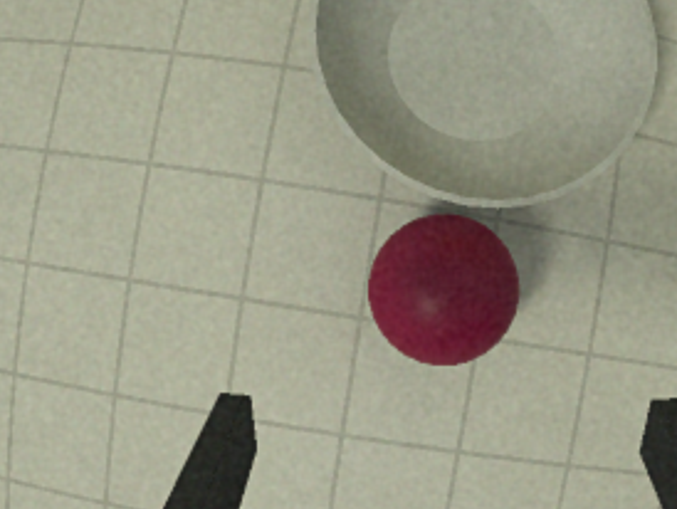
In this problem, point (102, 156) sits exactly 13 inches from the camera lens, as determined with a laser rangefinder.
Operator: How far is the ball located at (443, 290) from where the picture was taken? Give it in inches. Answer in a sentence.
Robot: The camera depth at the ball located at (443, 290) is 10.3 inches.
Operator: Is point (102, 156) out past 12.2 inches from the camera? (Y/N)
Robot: Y
